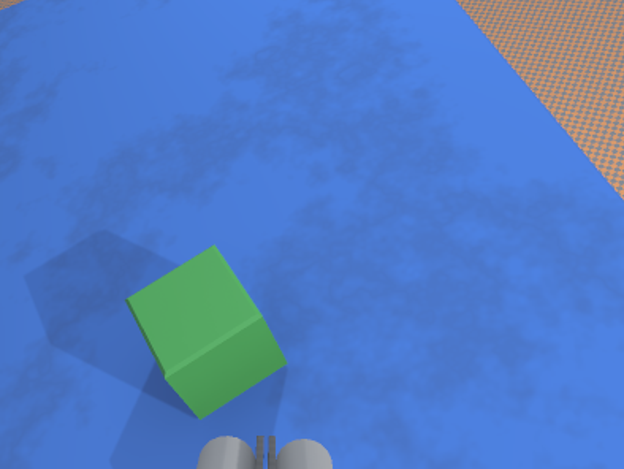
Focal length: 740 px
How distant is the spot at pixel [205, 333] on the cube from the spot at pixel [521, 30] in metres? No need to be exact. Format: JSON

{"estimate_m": 1.61}

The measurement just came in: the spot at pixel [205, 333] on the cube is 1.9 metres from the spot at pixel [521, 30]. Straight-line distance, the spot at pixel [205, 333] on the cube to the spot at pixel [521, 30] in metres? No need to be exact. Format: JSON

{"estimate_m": 1.9}

